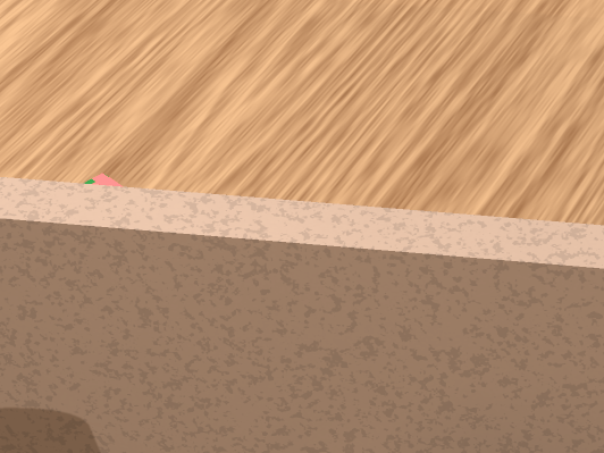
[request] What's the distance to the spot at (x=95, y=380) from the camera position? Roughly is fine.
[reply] ~0.41 metres
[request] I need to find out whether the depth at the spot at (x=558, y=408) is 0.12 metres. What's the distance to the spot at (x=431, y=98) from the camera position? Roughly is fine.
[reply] ~0.82 metres
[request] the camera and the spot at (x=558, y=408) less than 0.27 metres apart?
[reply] no
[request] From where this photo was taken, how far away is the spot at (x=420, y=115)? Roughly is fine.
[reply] ~0.81 metres
